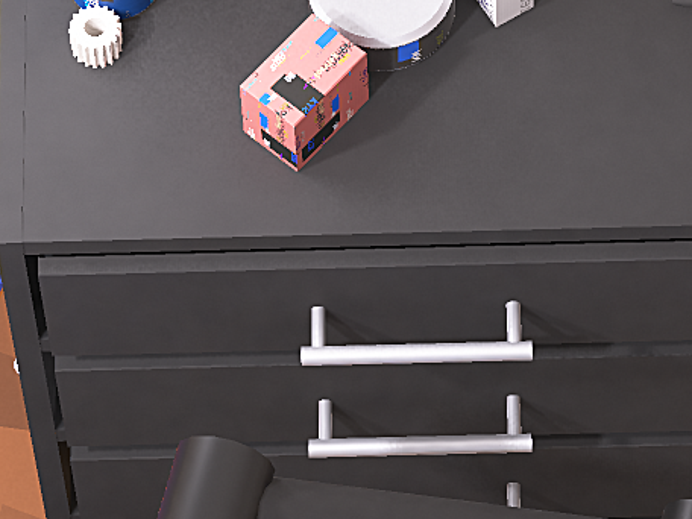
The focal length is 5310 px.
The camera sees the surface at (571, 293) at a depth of 3.06 metres.
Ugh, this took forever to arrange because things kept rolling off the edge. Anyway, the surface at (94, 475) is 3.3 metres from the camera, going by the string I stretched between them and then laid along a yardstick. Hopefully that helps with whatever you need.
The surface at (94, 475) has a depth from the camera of 3.3 metres.
